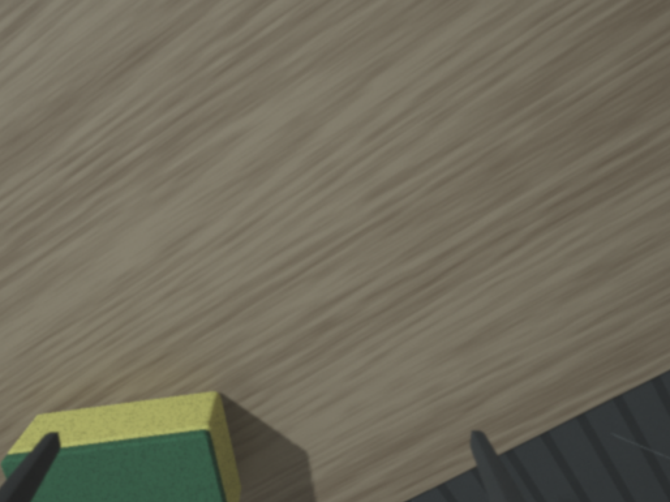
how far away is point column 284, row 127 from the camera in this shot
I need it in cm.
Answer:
about 24.8 cm
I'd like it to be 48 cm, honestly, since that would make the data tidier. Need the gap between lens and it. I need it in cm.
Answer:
about 24.8 cm
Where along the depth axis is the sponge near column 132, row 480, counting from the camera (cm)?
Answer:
about 25.2 cm
